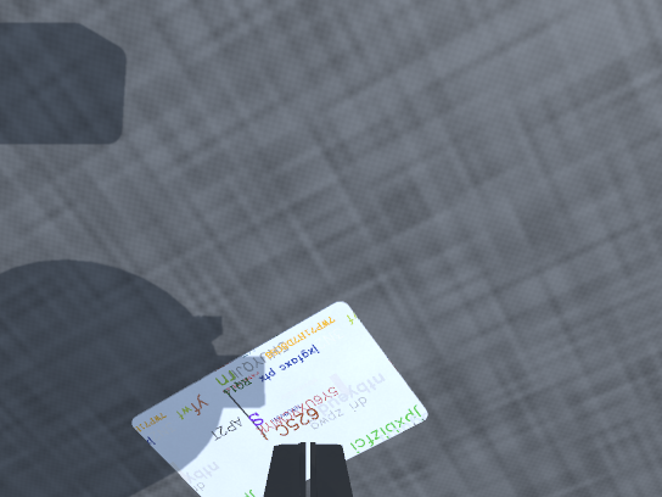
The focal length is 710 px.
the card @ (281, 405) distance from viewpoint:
0.233 metres
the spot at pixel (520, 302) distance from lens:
0.217 metres
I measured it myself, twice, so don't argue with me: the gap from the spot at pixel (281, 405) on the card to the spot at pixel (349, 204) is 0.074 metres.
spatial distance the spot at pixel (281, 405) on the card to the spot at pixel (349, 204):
0.074 metres
